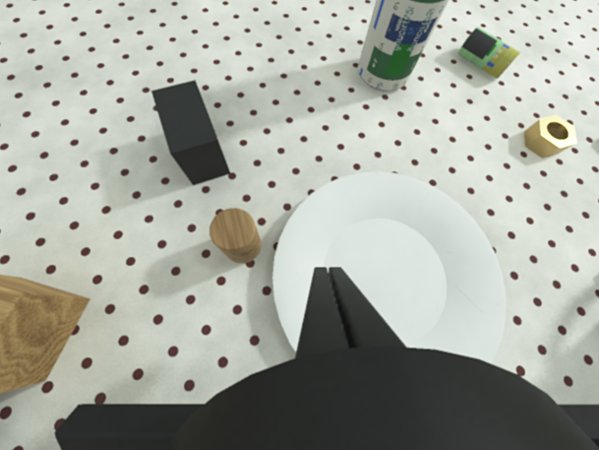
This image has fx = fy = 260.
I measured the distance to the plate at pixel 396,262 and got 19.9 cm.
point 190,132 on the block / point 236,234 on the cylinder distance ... 8.1 cm
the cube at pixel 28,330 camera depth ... 14.6 cm
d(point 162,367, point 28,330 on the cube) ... 7.5 cm
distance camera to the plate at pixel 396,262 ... 19.9 cm
